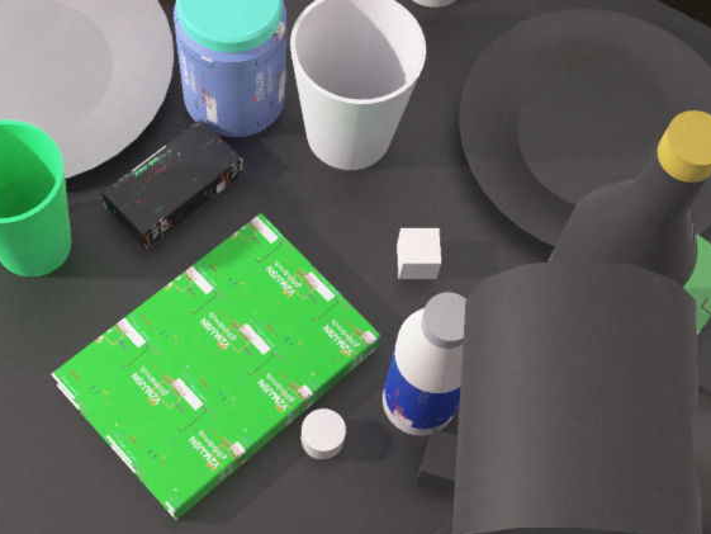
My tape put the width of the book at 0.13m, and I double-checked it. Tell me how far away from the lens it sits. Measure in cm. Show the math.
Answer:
Real span = 13.0 cm (as stated)
Edges: (160, 292), (279, 432)
Apparent span = sqrt((279 - 160)^2 + (432 - 292)^2) = 184 px
Focal length: about 1190 px
Depth = focal length * real span / apparent span = 1190 * 13.0 / 184 = 84.1 cm
